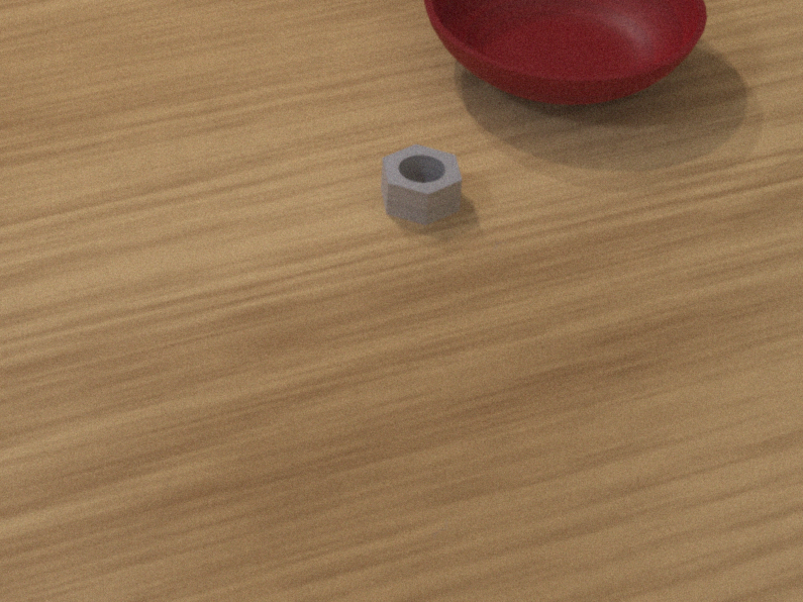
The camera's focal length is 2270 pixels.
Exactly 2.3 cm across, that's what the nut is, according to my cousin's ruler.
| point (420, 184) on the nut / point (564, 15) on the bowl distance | 11.8 cm |
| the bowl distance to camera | 74.4 cm |
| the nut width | 2.3 cm |
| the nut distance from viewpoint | 65.4 cm |
